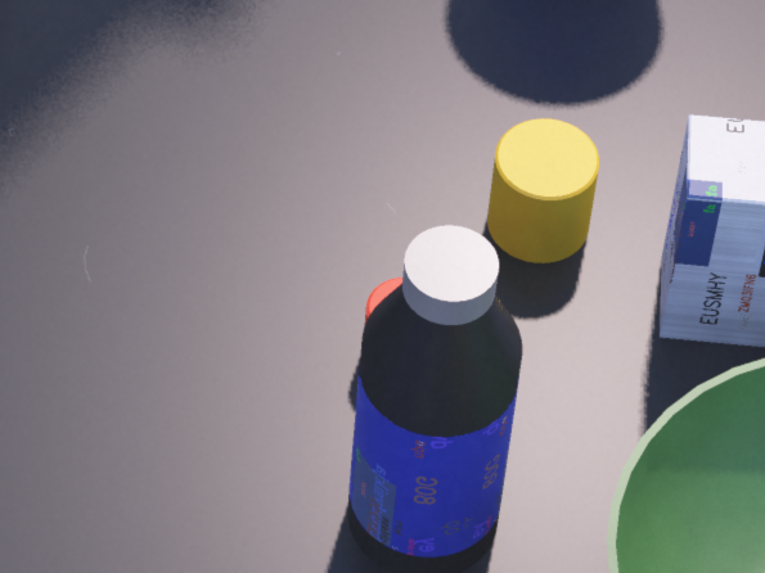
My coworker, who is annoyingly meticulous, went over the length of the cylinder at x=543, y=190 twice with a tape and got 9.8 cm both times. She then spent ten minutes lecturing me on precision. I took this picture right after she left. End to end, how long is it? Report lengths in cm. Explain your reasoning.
Actual span = 9.8 cm (your figure)
There's nothing to calculate: the length is 9.8 cm.
